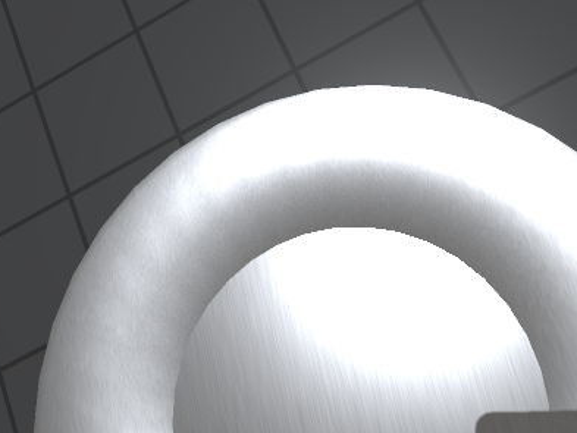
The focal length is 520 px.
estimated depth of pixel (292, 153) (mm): 186
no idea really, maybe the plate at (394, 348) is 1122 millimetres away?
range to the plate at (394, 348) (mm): 167
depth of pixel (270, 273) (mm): 187
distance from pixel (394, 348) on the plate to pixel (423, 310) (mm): 16
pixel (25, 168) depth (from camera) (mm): 237
